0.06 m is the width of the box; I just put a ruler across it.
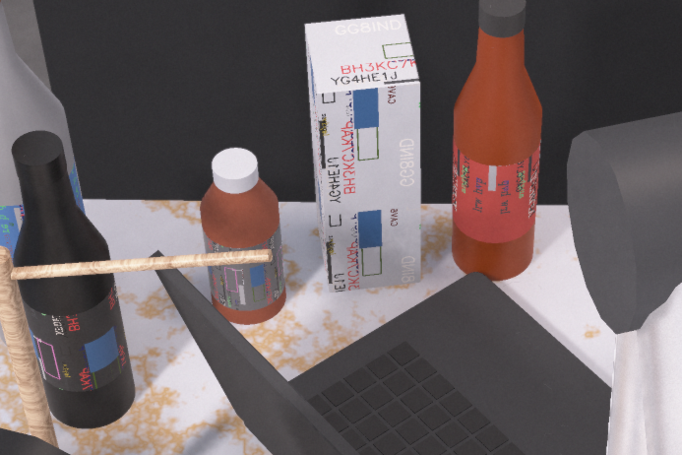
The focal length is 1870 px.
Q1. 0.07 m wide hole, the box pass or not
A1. Yes.

